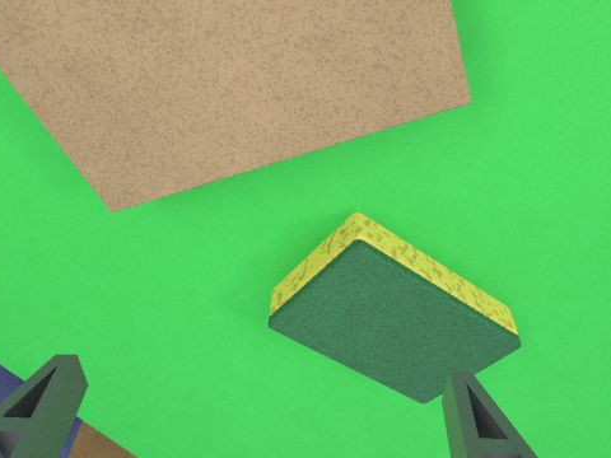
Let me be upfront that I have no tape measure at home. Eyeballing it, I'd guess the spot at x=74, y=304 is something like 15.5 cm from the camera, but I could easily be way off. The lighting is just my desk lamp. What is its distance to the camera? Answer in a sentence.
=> Relative to the camera, the spot at x=74, y=304 sits at a depth of 28.7 cm.
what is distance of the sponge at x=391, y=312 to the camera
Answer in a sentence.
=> Measured from the camera, the sponge at x=391, y=312 is 24.4 cm away.
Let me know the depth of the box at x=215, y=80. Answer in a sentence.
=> The range from the camera to the box at x=215, y=80 is 17.5 cm.
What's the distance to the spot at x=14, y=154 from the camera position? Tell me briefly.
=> The depth at the spot at x=14, y=154 is 22.7 cm.
